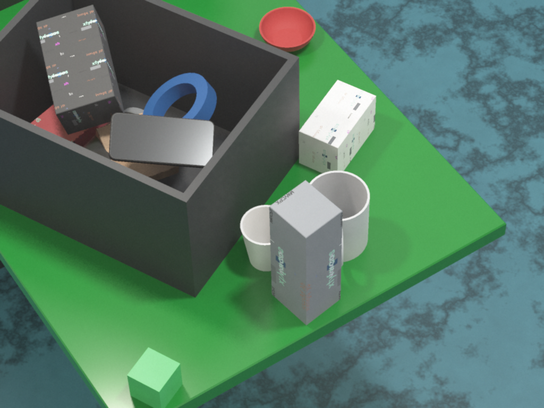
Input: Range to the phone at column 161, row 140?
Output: About 7.6 ft.
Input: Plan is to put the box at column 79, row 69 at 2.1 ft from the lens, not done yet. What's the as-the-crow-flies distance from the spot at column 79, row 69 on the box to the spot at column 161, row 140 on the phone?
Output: I'd say 0.5 ft.
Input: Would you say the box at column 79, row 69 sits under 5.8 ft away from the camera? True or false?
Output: false
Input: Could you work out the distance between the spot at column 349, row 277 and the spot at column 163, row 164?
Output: They're about 1 ft apart.
